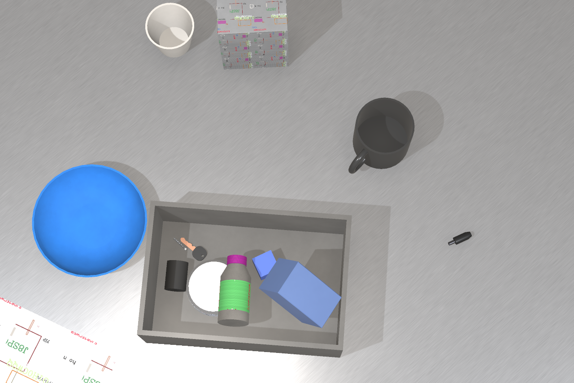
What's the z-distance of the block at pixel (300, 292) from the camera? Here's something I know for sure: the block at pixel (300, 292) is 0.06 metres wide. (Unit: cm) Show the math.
Physical size = 6.0 cm (as stated)
Opposite edges: (286, 310), (314, 275)
Size in the image = sqrt((314 - 286)**2 + (310 - 275)**2) = 45 px
Focal length ~ 1260 px
Depth = focal length * physical size / size in the image = 1260 * 6.0 / 45 = 168.0 cm
